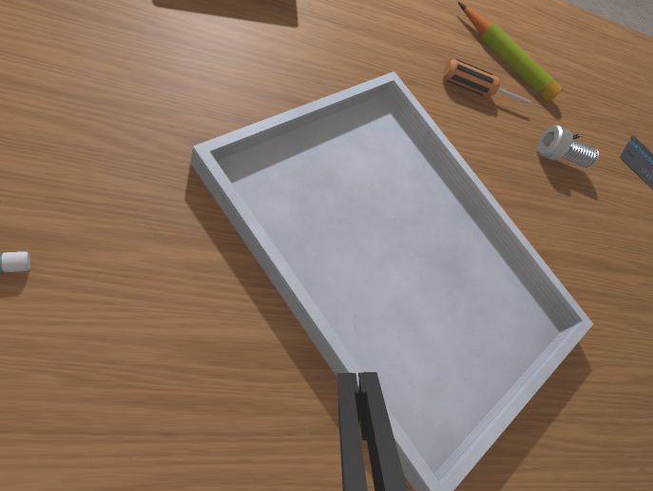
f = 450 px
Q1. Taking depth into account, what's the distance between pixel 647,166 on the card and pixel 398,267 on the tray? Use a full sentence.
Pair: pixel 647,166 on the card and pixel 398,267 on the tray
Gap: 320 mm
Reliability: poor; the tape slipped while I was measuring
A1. Between pixel 647,166 on the card and pixel 398,267 on the tray, the distance is 369 mm.

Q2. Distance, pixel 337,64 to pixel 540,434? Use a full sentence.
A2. The segment joining pixel 337,64 and pixel 540,434 has a length of 335 mm.

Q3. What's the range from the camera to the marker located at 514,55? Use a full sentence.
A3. Seen from the camera, the marker located at 514,55 lies at a depth of 476 mm.

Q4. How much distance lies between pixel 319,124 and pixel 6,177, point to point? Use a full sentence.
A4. Between pixel 319,124 and pixel 6,177, the distance is 213 mm.

